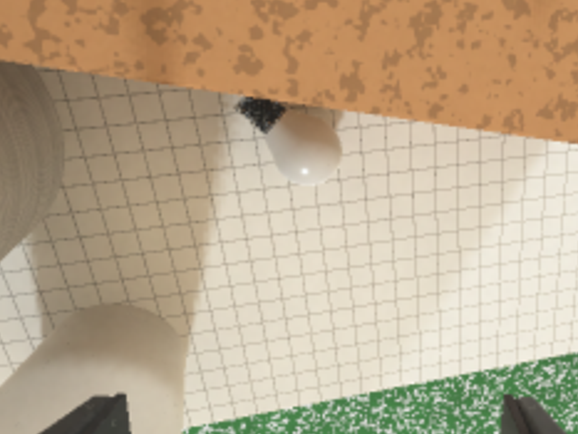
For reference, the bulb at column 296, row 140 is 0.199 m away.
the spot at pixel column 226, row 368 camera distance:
0.263 m
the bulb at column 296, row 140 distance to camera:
0.199 m
